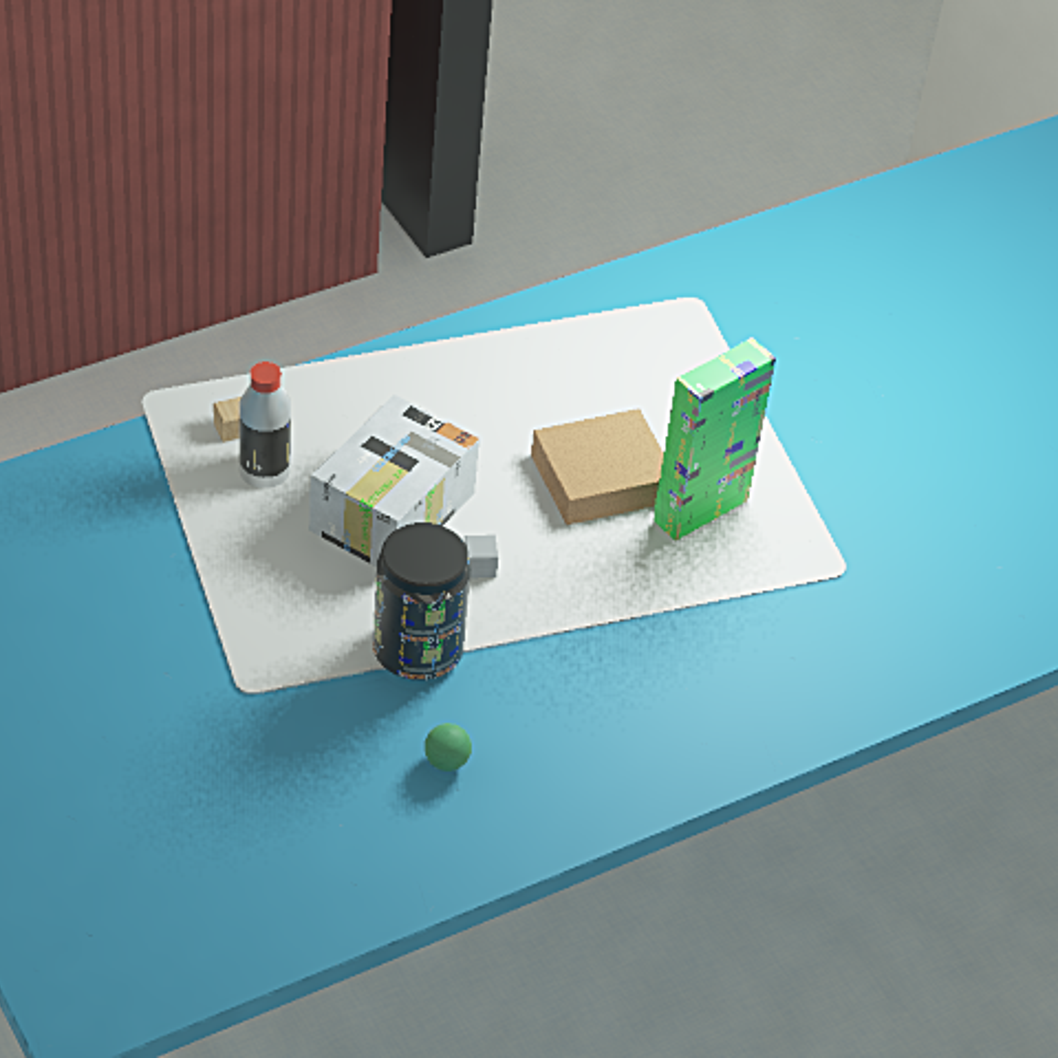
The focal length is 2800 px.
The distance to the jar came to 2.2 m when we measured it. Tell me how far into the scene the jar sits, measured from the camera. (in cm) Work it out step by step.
Distance ≈ 220.0 cm (from the question)
No estimate is needed, so the answer is 220.0 cm.
